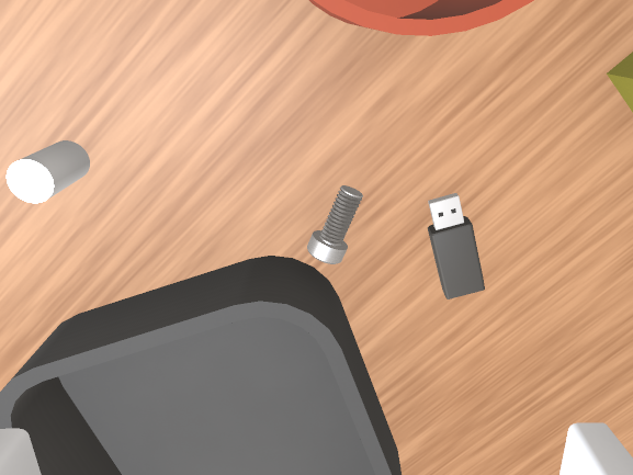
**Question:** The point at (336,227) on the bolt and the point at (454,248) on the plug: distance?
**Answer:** approx. 5 centimetres

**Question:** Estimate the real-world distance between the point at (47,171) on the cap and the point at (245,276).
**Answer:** approx. 7.8 centimetres

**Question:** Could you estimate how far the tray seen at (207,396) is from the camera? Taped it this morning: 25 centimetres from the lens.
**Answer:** 25 centimetres

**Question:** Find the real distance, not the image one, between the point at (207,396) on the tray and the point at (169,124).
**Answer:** approx. 12.5 centimetres

